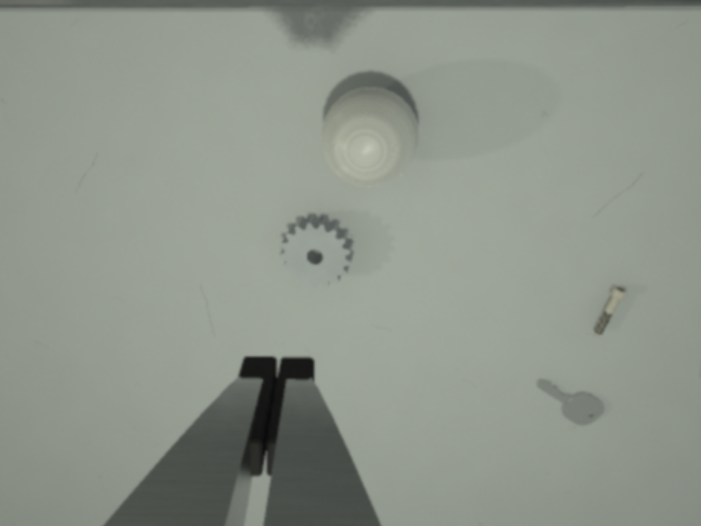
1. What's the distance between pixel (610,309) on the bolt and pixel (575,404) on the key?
Close to 85 mm.
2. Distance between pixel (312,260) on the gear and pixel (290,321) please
My estimate is 65 mm.
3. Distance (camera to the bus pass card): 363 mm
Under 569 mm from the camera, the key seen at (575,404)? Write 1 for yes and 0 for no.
1
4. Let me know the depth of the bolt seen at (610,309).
Its depth is about 407 mm.
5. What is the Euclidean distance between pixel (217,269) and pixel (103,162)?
~109 mm
